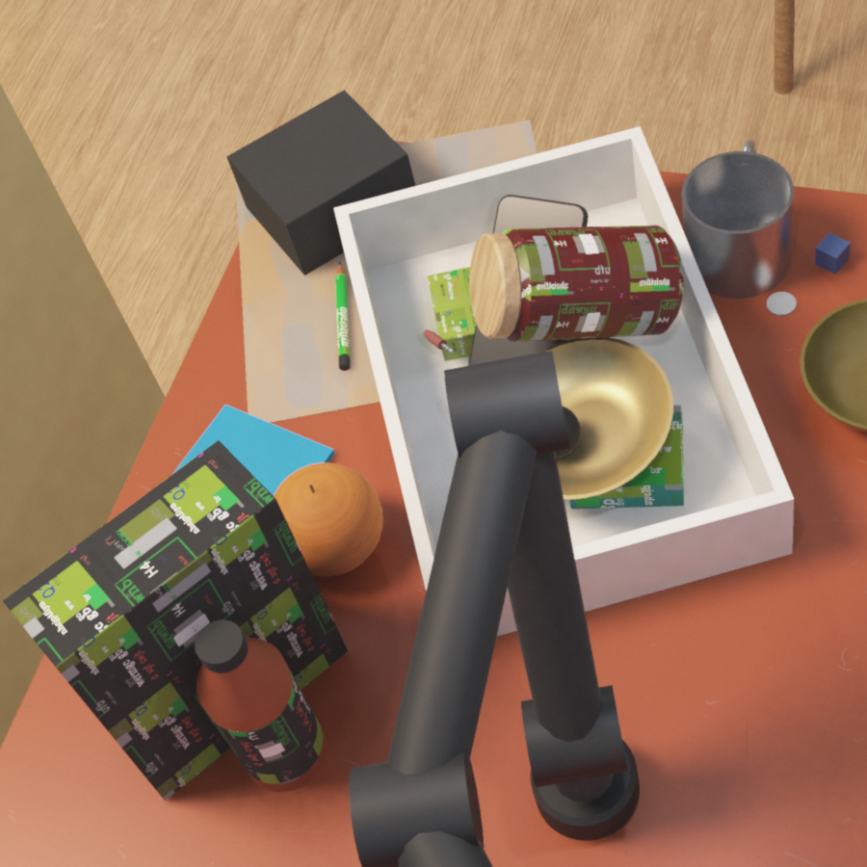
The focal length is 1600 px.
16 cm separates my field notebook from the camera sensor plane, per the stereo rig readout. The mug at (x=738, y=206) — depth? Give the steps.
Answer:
Physical size: about 8.5 cm
Edges: (683, 219), (792, 219)
Apparent size = 792 - 683 = 109 px
Depth = focal length * physical size / apparent size = 1600 * 8.5 / 109 = 124.8 cm
